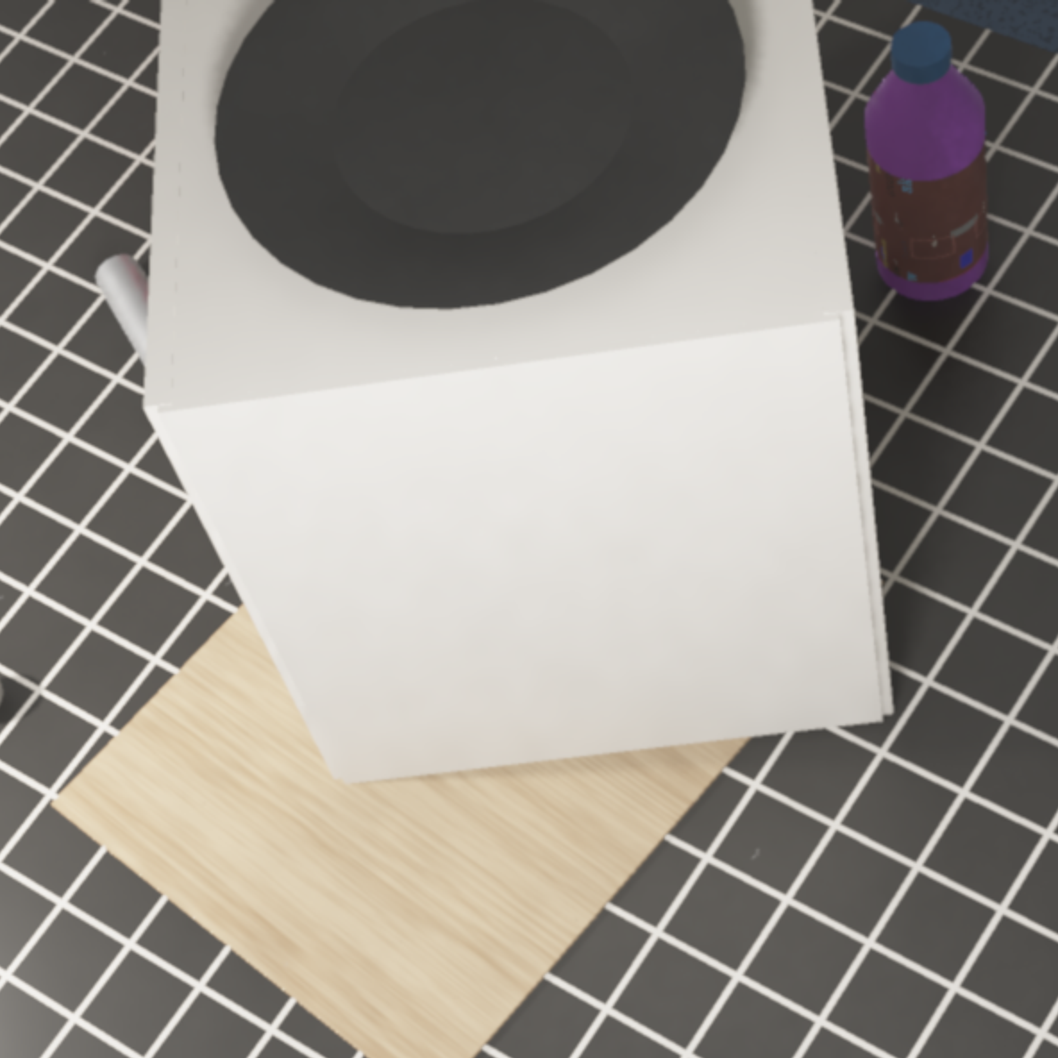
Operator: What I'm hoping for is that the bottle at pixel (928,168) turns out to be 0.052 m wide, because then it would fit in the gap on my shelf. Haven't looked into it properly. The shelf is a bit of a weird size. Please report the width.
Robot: 0.06 m
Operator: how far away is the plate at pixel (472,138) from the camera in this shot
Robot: 1.07 m
